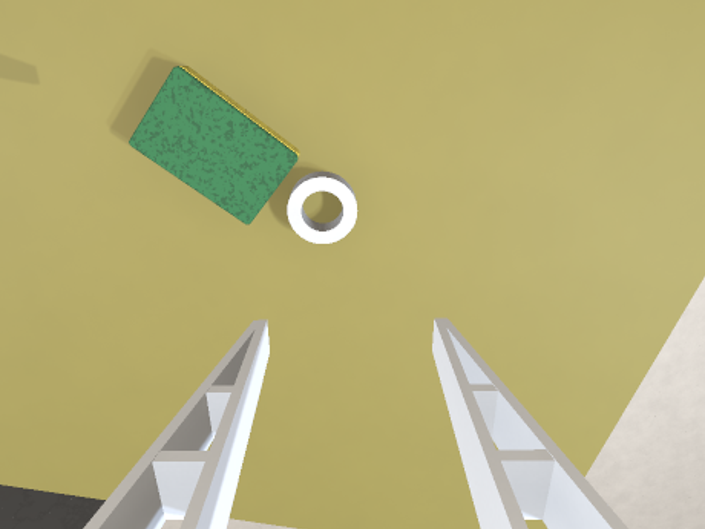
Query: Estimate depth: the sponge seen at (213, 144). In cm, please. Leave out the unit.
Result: 30.6
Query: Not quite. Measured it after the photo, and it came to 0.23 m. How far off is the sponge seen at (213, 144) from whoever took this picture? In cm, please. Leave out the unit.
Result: 23
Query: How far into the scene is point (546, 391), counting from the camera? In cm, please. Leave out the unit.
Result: 33.4
